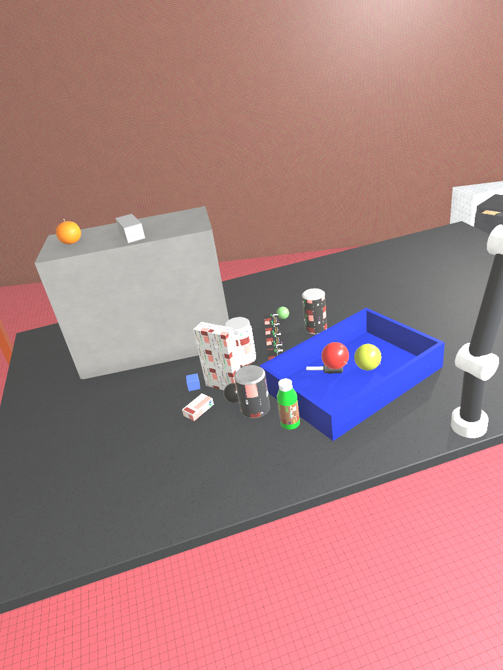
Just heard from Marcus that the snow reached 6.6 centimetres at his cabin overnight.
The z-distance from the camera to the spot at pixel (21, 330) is 355 centimetres.
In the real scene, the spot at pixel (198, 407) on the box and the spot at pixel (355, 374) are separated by 41 centimetres, point to point.
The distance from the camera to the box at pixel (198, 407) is 125 centimetres.
